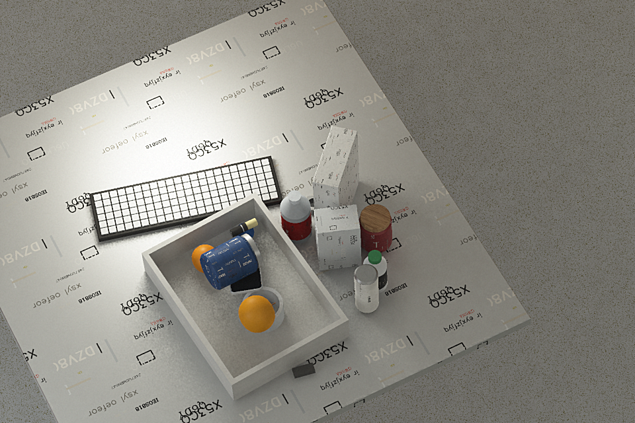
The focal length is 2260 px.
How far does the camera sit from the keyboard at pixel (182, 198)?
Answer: ~5.24 m
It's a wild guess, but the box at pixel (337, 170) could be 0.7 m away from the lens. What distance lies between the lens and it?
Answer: ~5.03 m
